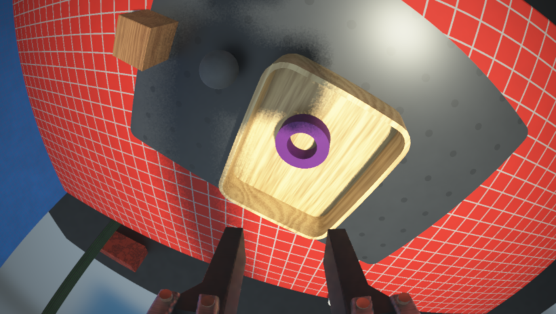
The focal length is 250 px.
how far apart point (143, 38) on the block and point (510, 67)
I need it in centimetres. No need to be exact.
37cm
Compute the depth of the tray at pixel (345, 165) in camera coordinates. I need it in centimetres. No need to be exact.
28cm
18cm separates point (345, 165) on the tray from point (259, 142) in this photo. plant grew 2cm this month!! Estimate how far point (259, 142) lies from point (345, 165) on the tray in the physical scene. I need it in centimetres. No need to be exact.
18cm
